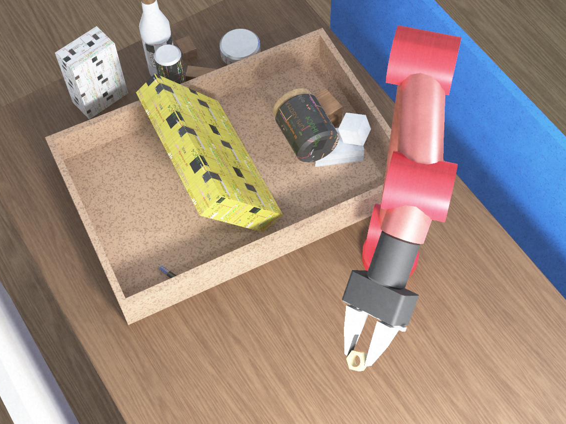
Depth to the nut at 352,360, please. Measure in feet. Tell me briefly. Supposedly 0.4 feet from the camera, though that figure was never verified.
Relative to the camera, the nut at 352,360 sits at a depth of 4.2 feet.
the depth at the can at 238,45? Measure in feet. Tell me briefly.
Measured from the camera, the can at 238,45 is 6.4 feet away.
